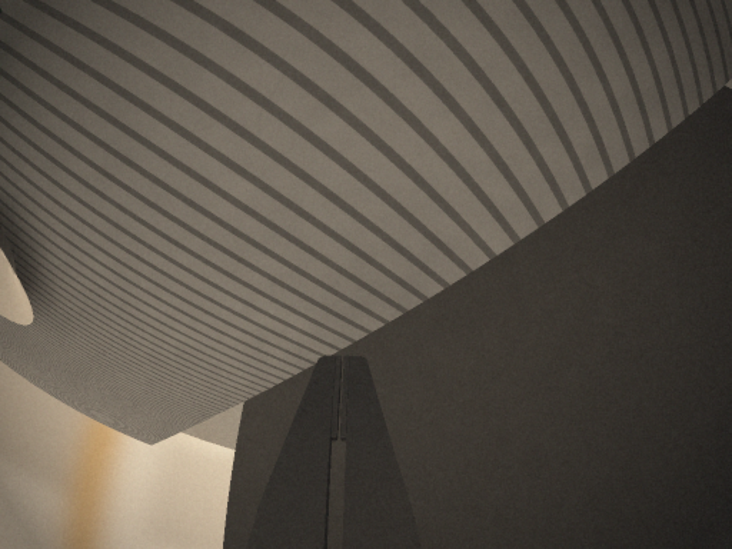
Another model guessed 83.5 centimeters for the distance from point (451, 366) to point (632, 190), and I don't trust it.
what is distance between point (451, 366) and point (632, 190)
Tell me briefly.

It comes to 29.1 centimeters.

